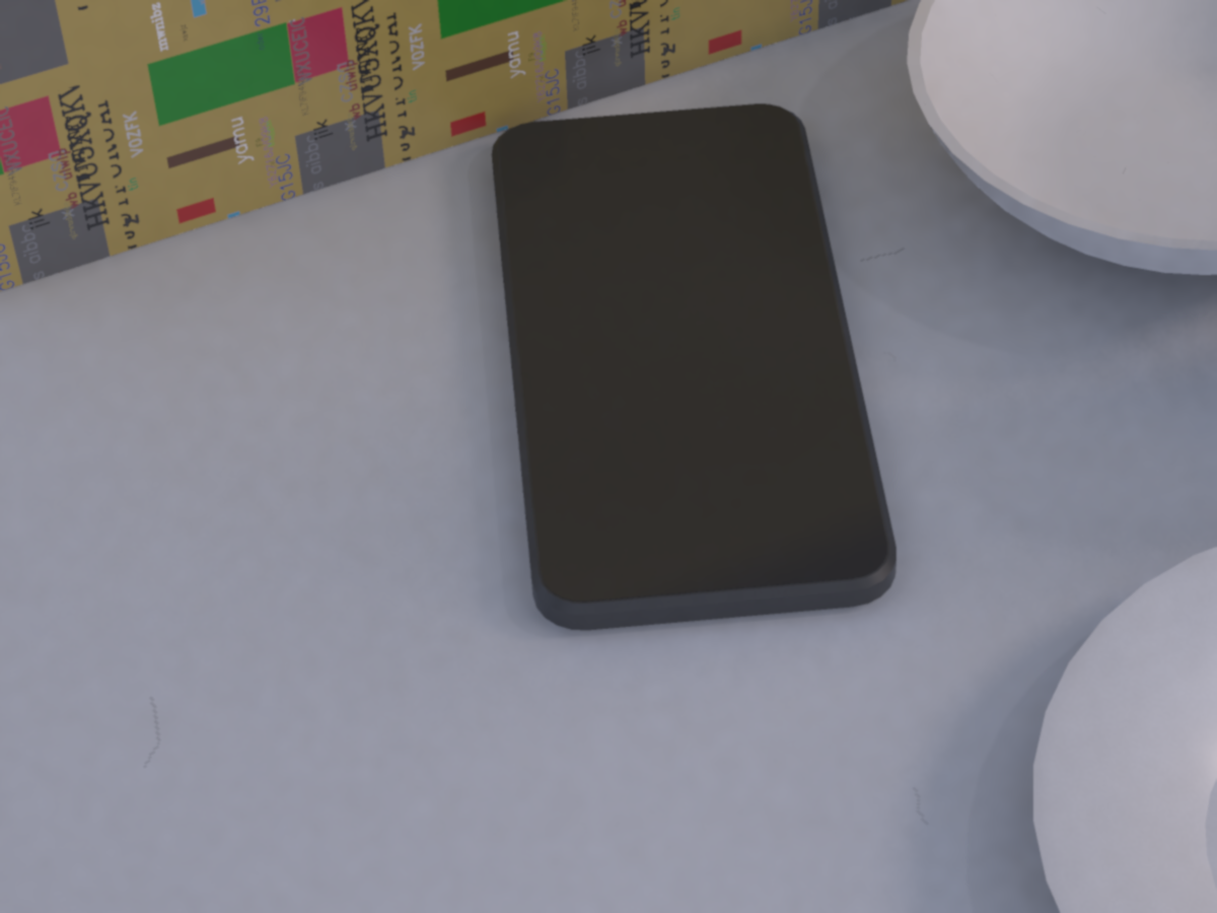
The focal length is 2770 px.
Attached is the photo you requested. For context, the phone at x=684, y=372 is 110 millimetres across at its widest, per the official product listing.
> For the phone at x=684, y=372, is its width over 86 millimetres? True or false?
True.
